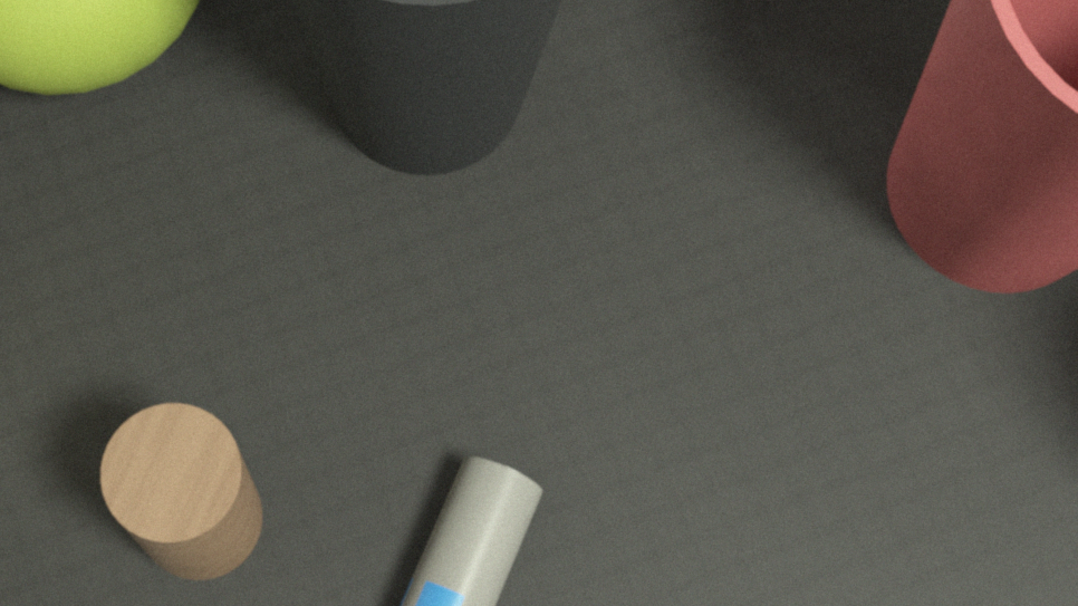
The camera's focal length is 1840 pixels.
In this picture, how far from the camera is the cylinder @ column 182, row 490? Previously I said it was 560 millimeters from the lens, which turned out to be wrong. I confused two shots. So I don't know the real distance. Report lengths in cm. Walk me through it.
True size ≈ 2.6 cm
Opposite edges: (132, 536), (237, 446)
Size in the image = √((237 - 132)² + (536 - 446)²) = 138 px
Depth = focal length × true size / size in the image = 1840 × 2.6 / 138 = 34.7 cm
